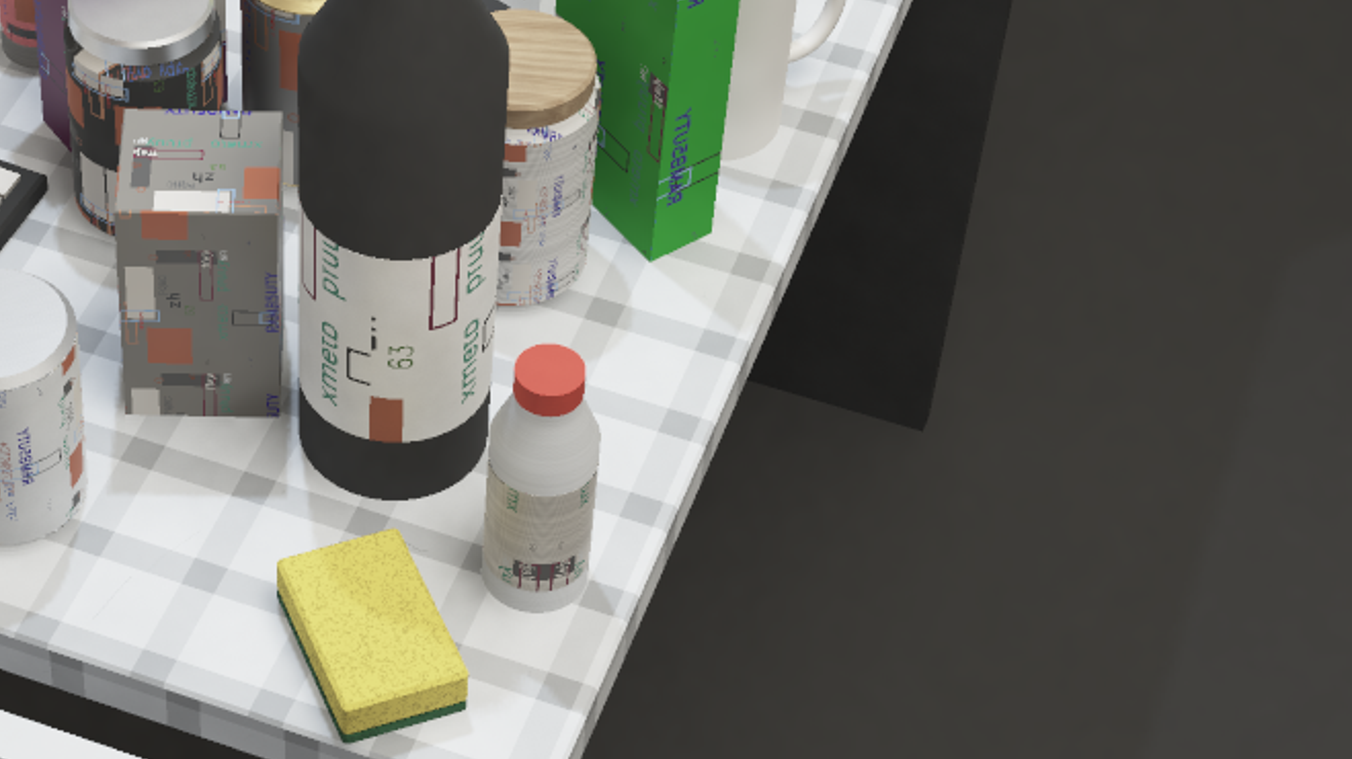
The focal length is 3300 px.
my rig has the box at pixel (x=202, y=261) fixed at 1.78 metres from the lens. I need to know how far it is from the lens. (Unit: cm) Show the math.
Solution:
Distance ≈ 178.0 cm (your figure)
So the depth is 178.0 cm.
